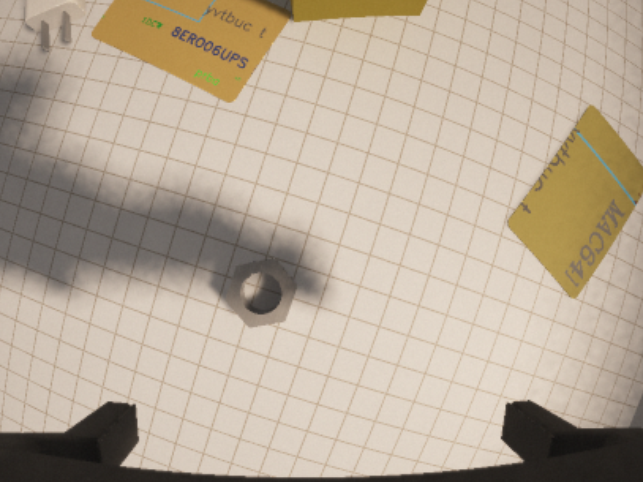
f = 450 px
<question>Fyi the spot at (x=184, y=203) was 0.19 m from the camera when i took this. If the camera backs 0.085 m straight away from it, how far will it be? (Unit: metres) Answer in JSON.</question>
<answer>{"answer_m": 0.275}</answer>
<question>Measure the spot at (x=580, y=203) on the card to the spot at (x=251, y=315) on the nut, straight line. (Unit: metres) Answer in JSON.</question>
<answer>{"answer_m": 0.168}</answer>
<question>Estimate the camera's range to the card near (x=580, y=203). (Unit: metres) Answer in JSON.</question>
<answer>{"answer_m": 0.199}</answer>
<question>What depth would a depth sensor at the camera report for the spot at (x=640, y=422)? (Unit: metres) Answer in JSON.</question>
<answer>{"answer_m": 0.463}</answer>
